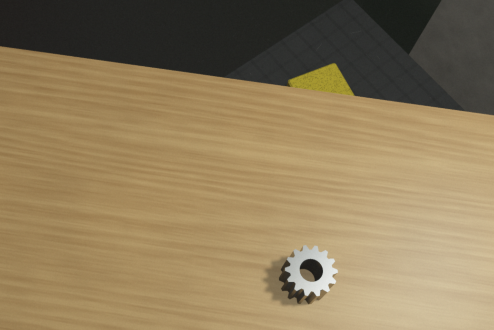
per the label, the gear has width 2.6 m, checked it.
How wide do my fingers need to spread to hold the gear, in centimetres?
I think there's been a mix-up: it looks like 2.6 centimeters, not 2.6 m.
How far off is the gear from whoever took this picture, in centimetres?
Approximately 32.9 centimeters.
